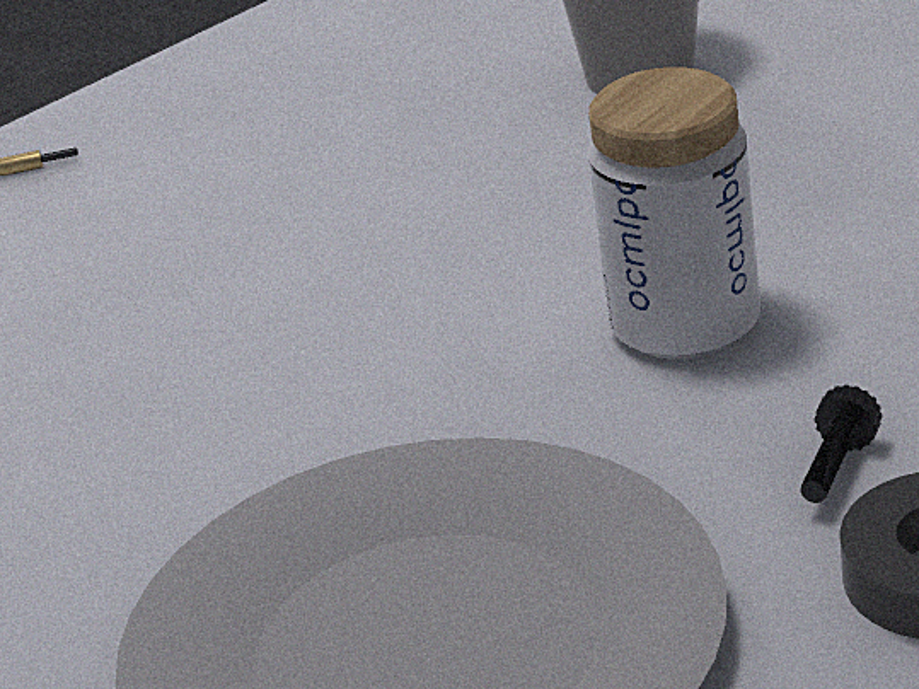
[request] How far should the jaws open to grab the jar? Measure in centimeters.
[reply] 6.1 centimetres
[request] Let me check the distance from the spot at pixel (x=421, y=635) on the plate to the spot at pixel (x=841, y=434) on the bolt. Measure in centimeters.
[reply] 17.4 centimetres
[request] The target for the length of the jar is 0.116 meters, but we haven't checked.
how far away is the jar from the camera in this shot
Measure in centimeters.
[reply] 91.2 centimetres
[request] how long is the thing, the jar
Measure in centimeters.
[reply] 11.5 centimetres
